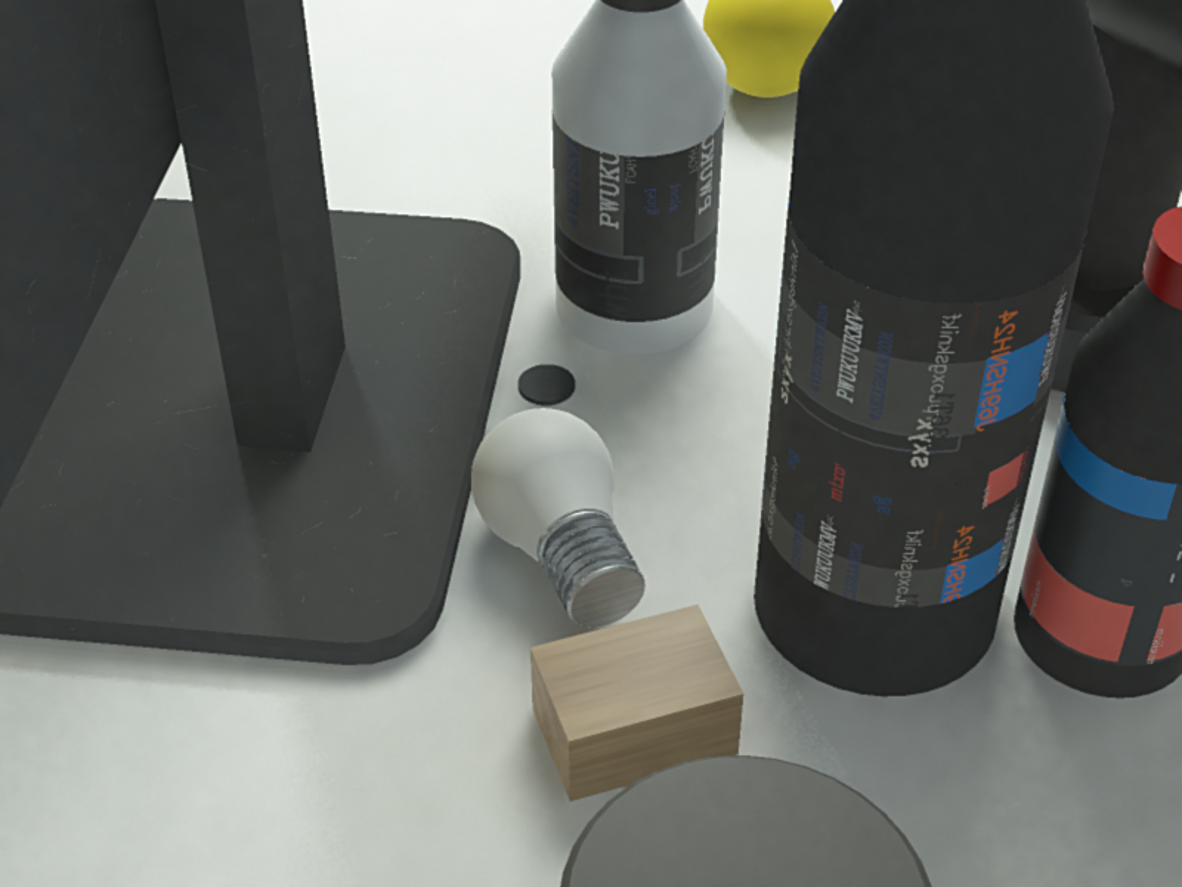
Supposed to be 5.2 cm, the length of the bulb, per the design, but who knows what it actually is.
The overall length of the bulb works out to 7.2 cm.
